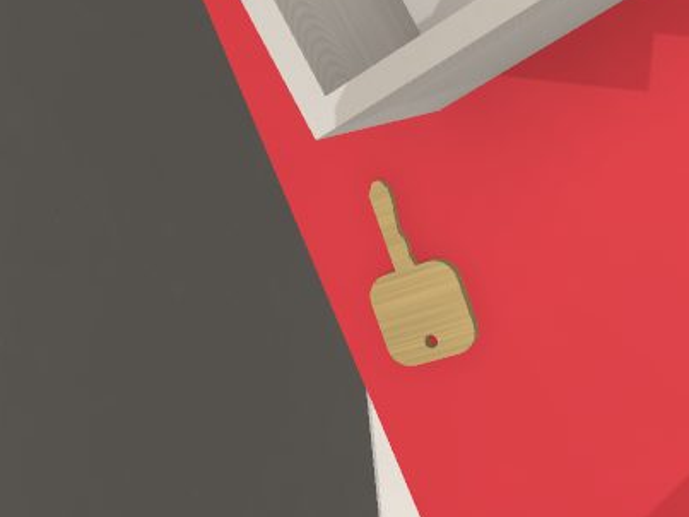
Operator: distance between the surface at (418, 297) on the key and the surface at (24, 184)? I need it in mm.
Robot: approx. 428 millimeters
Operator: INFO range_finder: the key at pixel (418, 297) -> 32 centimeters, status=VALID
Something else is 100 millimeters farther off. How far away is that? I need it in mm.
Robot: 420 millimeters
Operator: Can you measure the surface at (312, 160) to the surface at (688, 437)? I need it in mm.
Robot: approx. 131 millimeters
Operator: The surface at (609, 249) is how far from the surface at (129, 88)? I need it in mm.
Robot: approx. 550 millimeters
